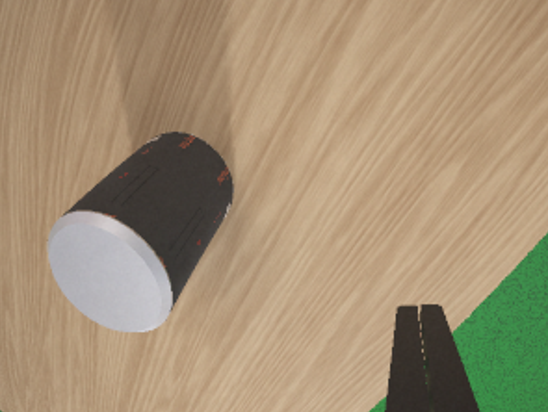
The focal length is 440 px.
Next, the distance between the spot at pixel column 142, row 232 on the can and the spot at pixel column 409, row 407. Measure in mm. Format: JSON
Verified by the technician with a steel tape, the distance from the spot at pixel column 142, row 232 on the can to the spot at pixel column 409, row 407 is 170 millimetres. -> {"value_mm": 170}
